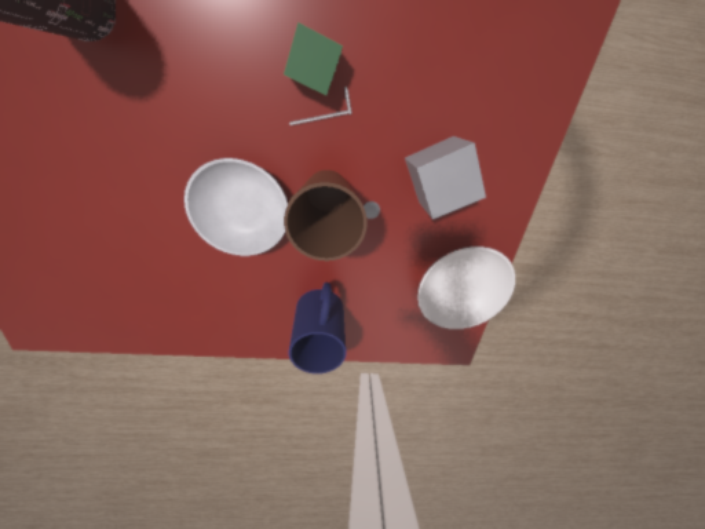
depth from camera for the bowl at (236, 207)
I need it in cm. about 35.6 centimeters
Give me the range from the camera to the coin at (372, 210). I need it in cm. about 37 centimeters
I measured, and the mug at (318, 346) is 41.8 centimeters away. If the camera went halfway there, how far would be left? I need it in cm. 20.9 centimeters
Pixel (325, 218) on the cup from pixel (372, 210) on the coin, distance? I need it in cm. about 6.1 centimeters
